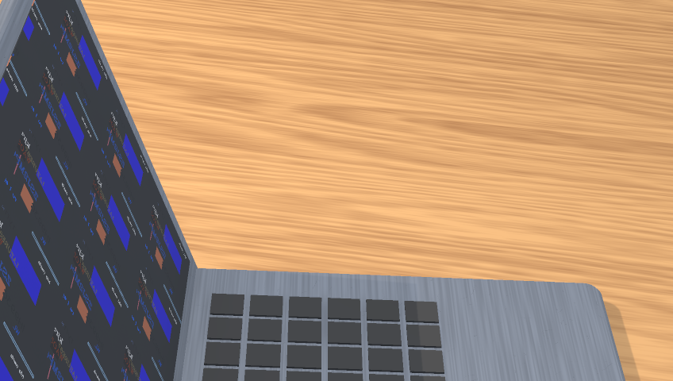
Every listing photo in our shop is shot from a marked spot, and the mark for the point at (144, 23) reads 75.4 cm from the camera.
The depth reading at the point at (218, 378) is 49.5 cm.
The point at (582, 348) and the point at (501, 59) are 25.4 cm apart.
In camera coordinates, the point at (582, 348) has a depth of 52.1 cm.
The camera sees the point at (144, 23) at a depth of 75.4 cm.
